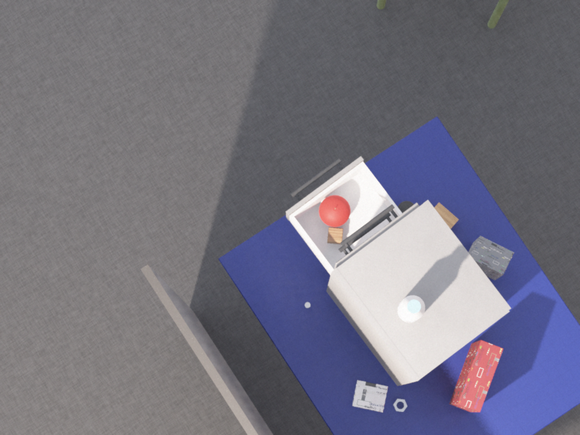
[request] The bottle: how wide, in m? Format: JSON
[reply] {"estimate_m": 0.06}
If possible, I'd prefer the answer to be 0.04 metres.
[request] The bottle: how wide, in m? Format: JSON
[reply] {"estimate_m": 0.06}
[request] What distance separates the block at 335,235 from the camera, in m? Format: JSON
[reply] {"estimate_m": 3.72}
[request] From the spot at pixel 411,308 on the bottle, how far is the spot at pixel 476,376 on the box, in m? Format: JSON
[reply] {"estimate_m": 0.52}
